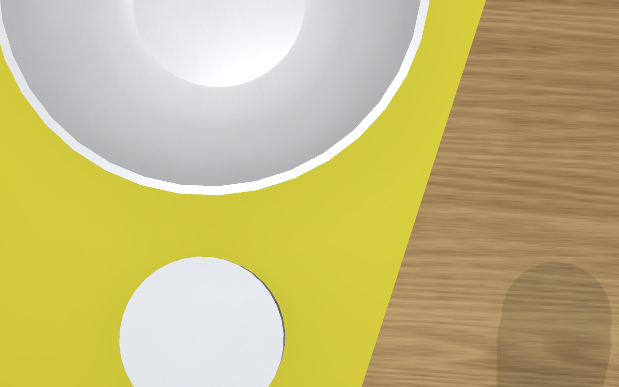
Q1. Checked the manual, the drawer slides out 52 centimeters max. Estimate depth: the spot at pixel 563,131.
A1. 94.9 centimeters

